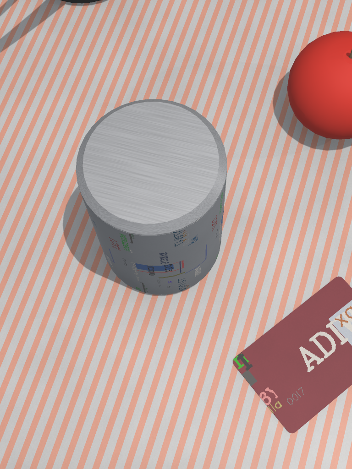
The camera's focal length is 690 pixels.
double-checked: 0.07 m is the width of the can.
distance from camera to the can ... 0.327 m.
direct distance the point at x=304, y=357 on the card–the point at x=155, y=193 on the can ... 0.147 m.
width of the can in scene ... 0.07 m.
